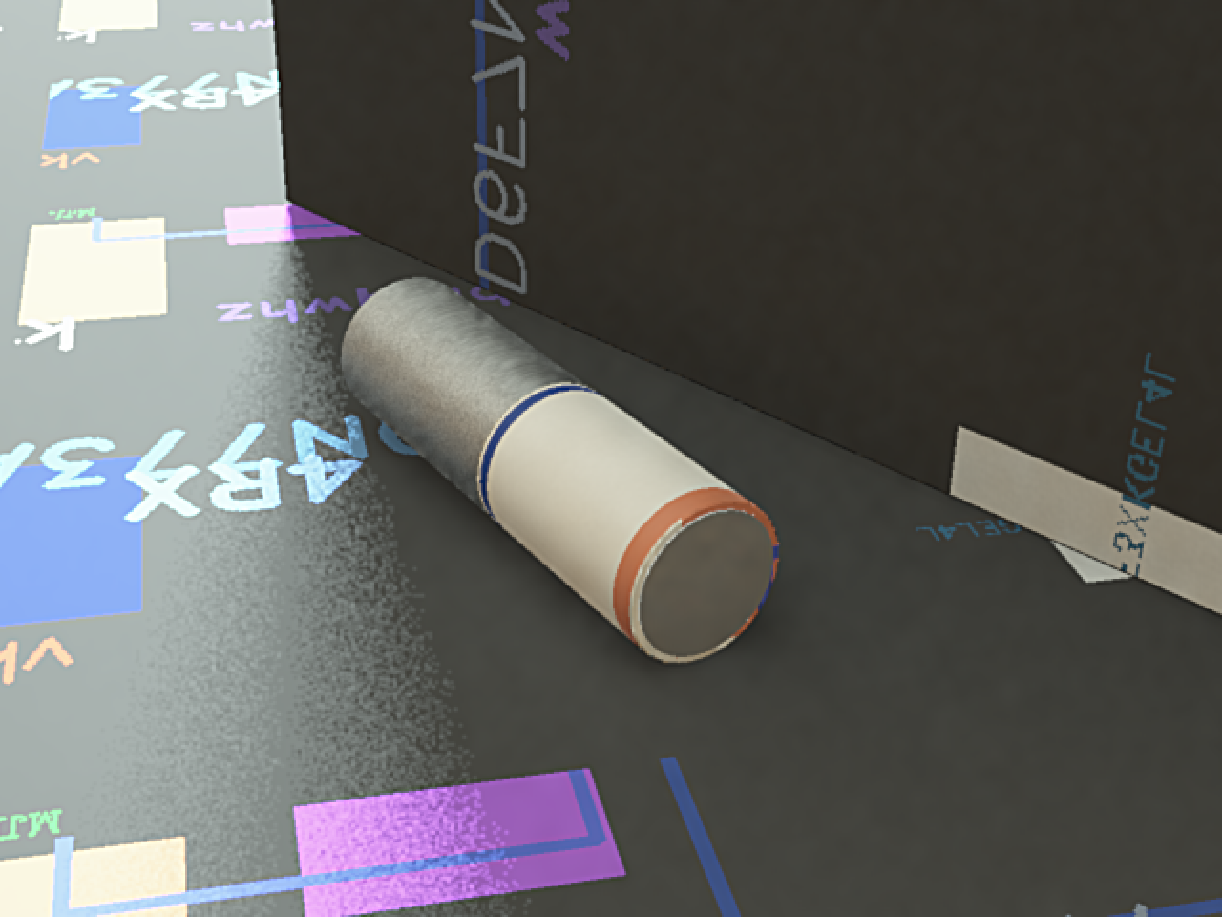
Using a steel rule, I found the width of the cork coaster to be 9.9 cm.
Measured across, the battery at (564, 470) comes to 2 cm.
